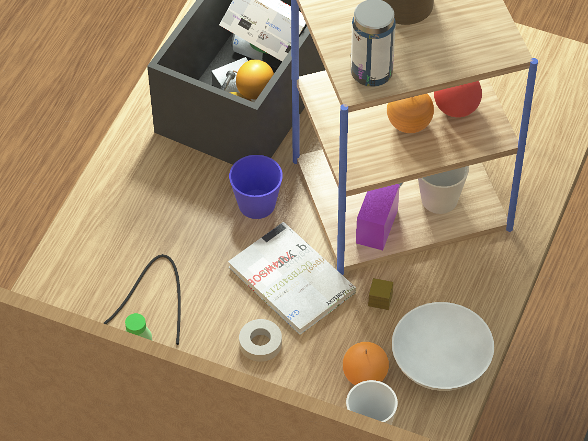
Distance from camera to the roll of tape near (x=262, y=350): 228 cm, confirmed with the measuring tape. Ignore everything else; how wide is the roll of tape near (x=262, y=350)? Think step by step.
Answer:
Distance from the camera = 228.0 cm (from the question)
Opposite edges: (239, 340), (281, 340)
Apparent size = 281 − 239 = 42 px
Focal length ≈ 1870 px
Physical size = distance from the camera × apparent size / focal length = 228.0 × 42 / 1870 = 5.1 cm
